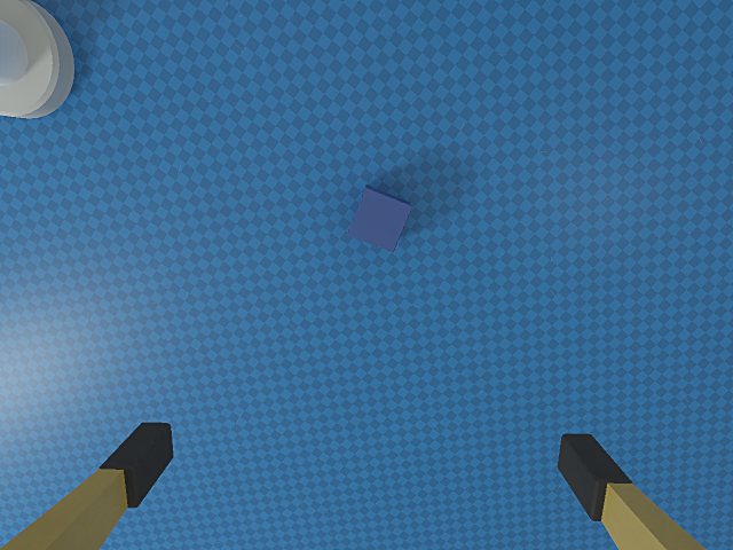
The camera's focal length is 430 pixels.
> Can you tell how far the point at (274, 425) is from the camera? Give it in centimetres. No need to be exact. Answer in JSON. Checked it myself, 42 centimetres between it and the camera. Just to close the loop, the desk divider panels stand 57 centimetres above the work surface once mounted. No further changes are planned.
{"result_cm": 42}
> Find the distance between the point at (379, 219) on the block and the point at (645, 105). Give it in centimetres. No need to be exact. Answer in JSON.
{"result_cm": 23}
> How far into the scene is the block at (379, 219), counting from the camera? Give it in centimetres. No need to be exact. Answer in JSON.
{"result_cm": 33}
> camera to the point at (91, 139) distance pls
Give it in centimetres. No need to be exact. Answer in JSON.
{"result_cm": 35}
